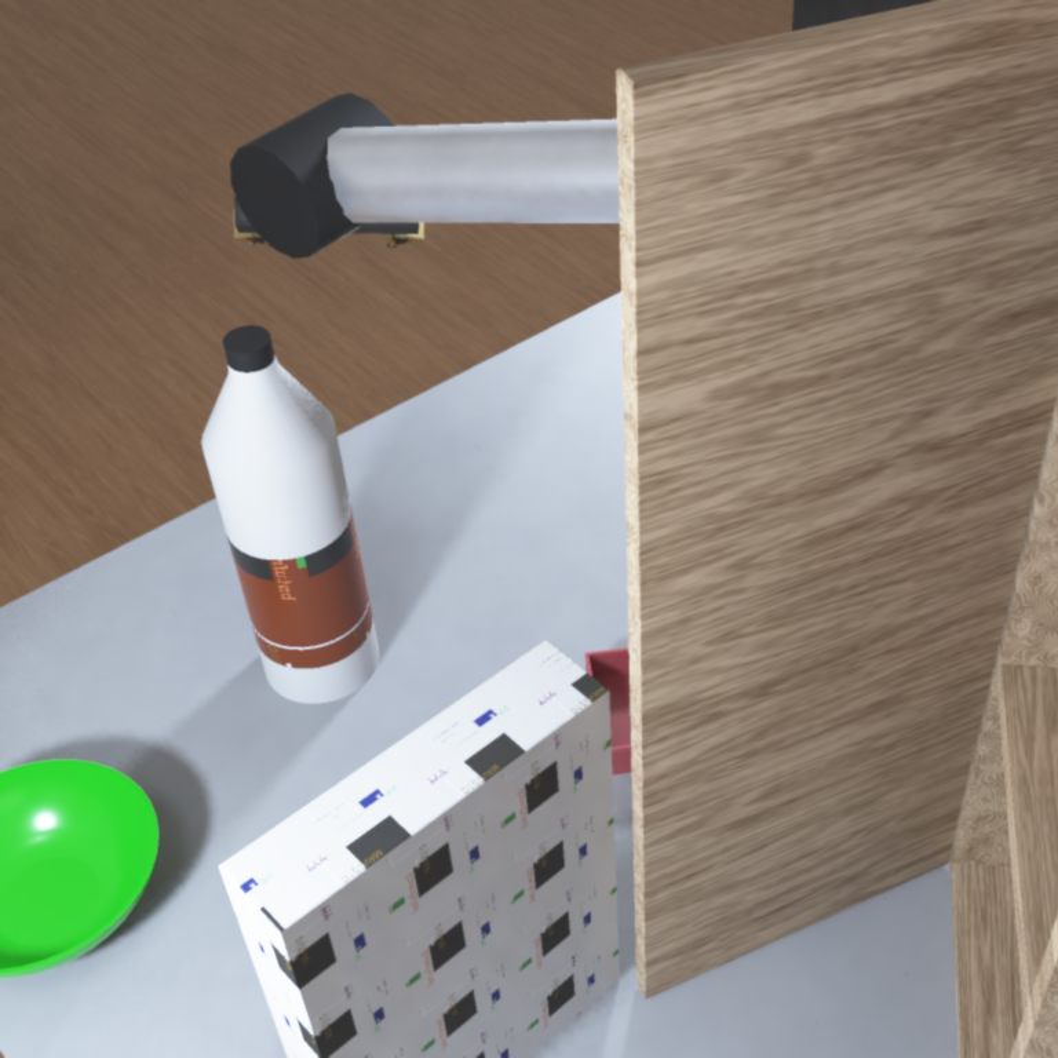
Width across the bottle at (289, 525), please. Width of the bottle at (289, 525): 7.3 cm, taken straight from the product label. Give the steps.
Real size ≈ 7.3 cm, as given
So the width is 7.3 cm.
